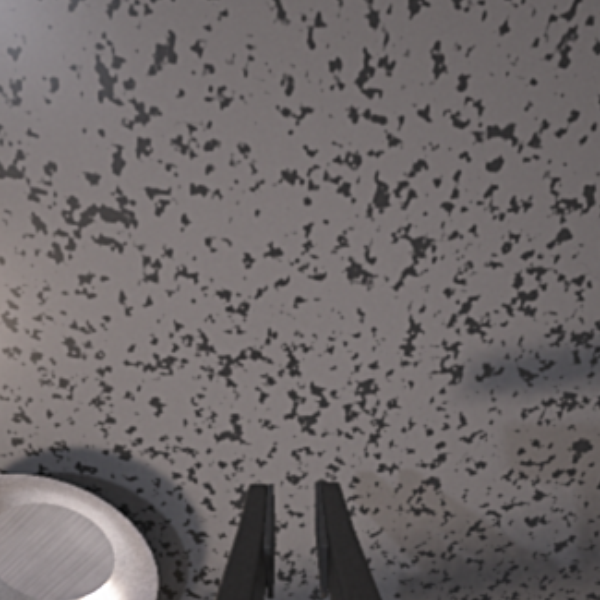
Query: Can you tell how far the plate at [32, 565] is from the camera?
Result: About 232 millimetres
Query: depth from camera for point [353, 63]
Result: About 205 millimetres
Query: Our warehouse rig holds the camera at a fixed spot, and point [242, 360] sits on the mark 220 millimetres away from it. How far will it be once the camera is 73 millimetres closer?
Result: 147 millimetres
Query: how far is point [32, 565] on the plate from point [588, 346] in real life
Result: About 366 millimetres
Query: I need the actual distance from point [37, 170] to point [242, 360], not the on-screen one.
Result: About 131 millimetres
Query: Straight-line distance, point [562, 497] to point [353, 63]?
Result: About 276 millimetres
